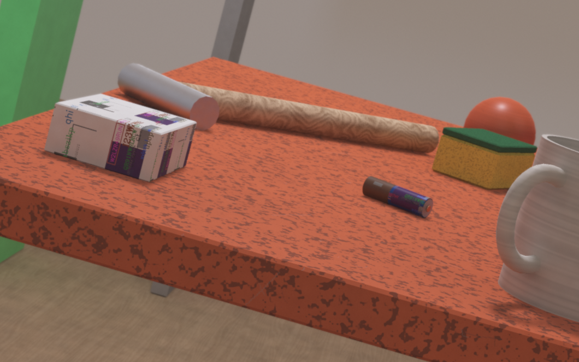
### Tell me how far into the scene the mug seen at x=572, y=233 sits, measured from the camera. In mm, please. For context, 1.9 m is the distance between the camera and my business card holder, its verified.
~806mm

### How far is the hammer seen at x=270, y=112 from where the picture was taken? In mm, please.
~1216mm

